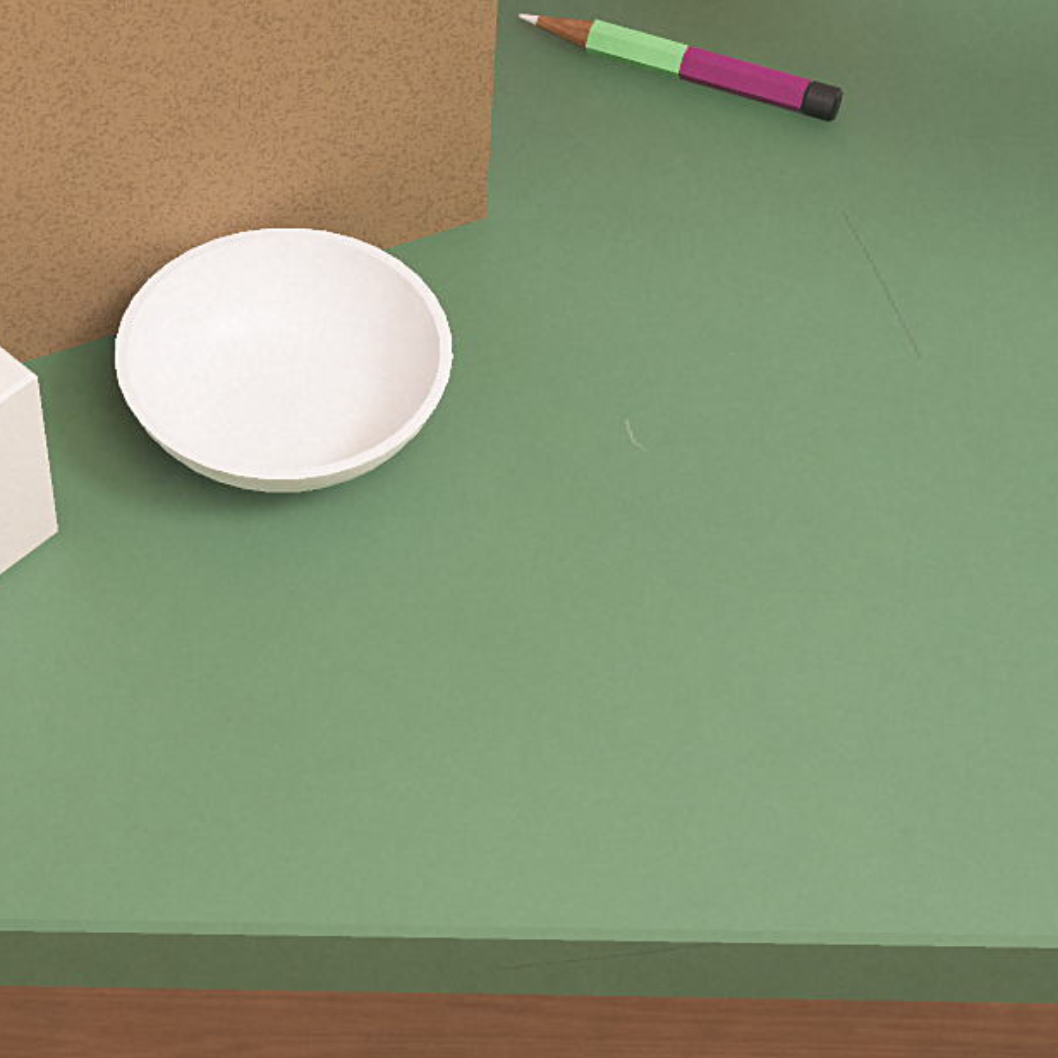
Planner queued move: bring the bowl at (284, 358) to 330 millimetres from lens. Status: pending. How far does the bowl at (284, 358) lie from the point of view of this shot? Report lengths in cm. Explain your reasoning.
Actual size ≈ 8.5 cm
Opposite edges: (115, 360), (450, 360)
Size in pixels = 450 - 115 = 335 px
Focal length ≈ 2720 px
Depth = focal length × actual size / size in pixels = 2720 × 8.5 / 335 = 69.0 cm
